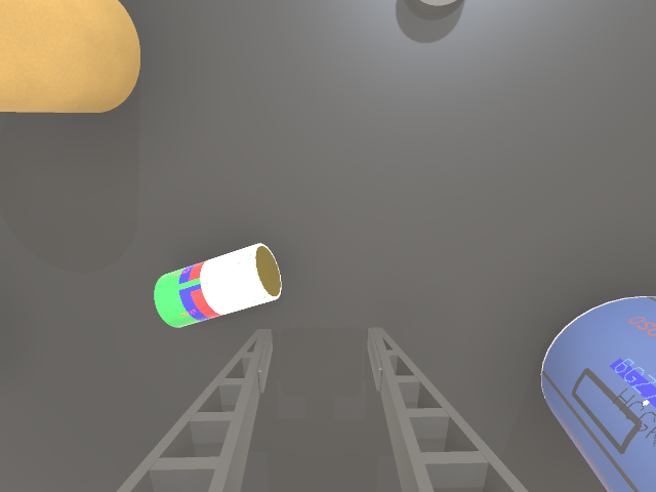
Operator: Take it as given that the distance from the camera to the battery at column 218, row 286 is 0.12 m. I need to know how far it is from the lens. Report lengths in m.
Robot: 0.12
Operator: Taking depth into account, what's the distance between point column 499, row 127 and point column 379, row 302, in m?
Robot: 0.076
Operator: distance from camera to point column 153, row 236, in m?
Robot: 0.142
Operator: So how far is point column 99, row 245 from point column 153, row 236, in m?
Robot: 0.026
